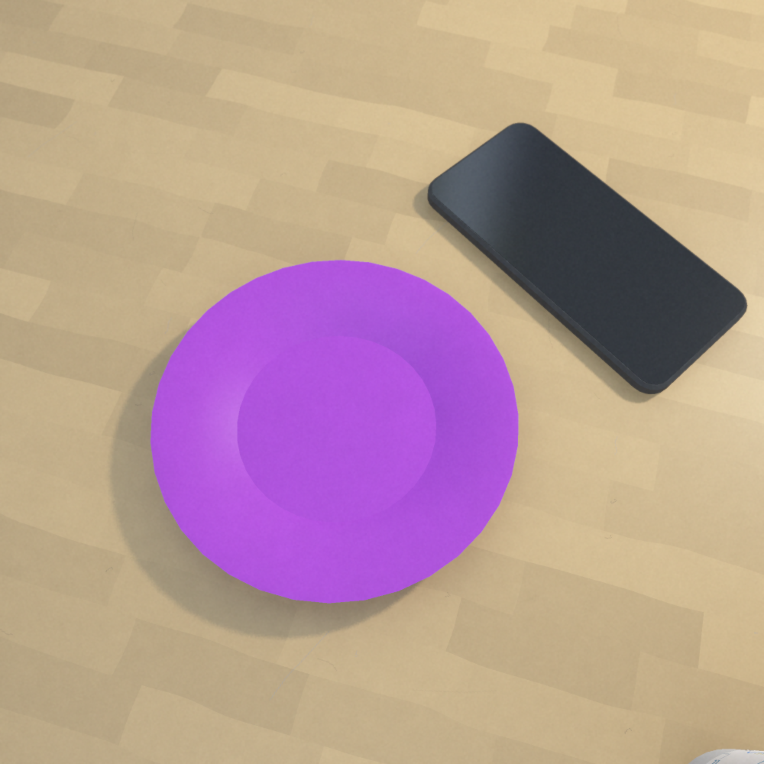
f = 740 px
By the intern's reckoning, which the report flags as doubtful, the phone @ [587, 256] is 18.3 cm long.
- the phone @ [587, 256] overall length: 15.5 cm
